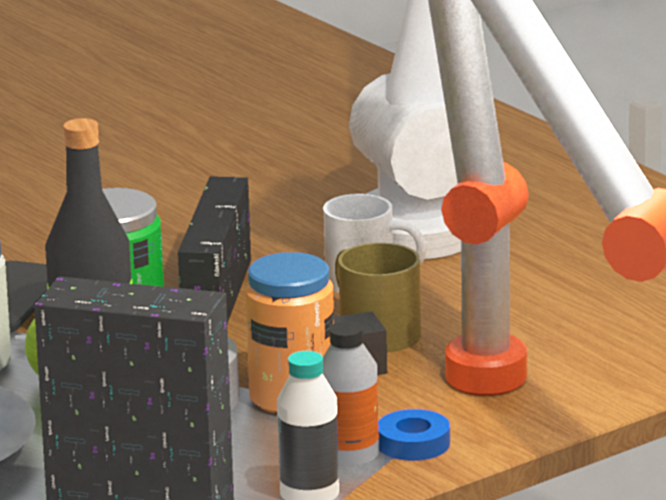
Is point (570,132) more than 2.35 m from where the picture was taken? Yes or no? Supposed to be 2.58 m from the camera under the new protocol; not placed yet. yes
